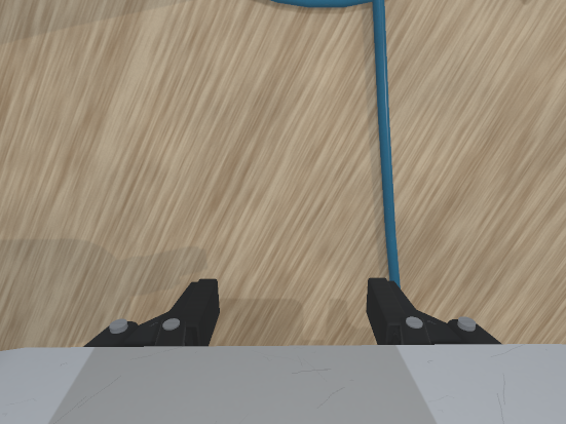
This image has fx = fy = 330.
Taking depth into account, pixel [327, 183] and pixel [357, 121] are 38 millimeters apart.
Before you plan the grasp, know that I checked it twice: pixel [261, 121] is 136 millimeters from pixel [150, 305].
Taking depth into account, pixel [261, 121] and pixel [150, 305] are 136 millimeters apart.
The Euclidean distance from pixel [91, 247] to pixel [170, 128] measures 88 millimeters.
